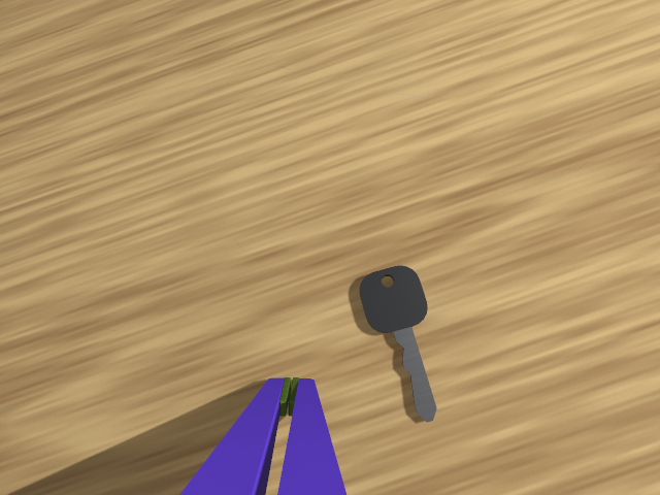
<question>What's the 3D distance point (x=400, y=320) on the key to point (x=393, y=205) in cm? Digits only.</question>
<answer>3.9</answer>
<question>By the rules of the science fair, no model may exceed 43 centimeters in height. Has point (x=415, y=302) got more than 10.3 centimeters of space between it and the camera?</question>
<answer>yep</answer>
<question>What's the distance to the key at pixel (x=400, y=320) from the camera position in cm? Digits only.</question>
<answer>12.8</answer>
